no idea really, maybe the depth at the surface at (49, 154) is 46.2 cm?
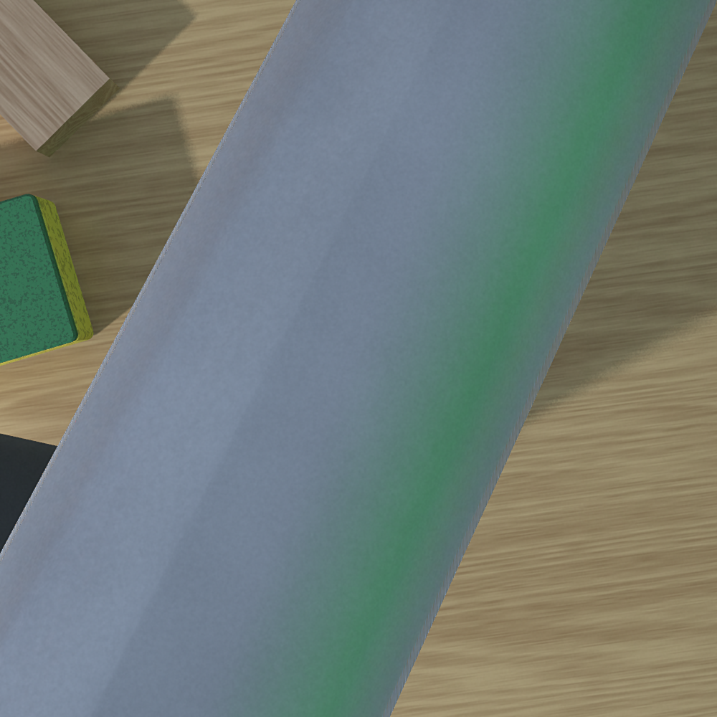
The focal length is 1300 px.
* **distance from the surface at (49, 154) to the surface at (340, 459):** 41 cm
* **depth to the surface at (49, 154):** 57.1 cm
